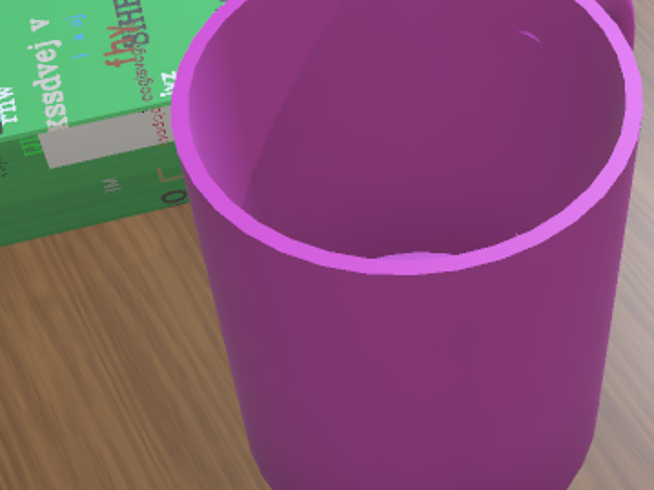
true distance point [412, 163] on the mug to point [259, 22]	2.5 inches
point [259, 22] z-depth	10.2 inches
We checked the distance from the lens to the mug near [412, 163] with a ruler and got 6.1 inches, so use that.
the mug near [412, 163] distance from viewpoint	6.1 inches
